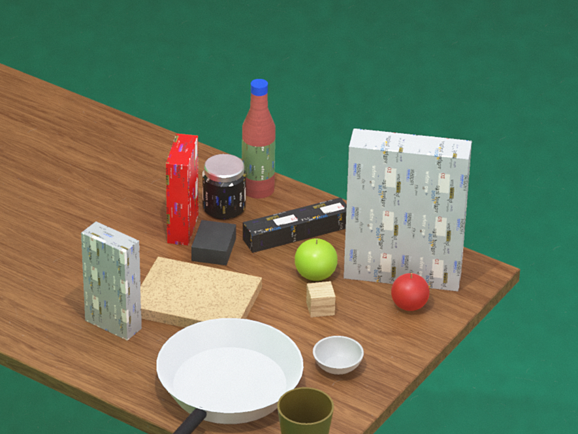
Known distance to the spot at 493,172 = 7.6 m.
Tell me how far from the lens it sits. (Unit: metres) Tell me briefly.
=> From what you told me, 7.6 m.
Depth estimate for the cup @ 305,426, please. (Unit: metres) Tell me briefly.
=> Depth: 4.67 m.
